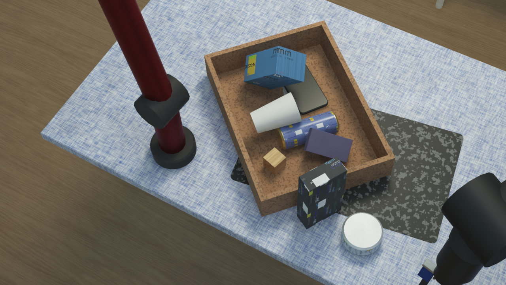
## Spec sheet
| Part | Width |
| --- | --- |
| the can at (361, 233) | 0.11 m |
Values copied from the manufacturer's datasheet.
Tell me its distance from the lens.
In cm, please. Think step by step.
True span = 11.0 cm (your figure)
Opposite edges: (342, 228), (381, 238)
Apparent span = √((381 - 342)² + (238 - 228)²) = 40 px
Focal length ≈ 710 px
Depth = focal length · true span / apparent span = 710 · 11.0 / 40 = 195.2 cm
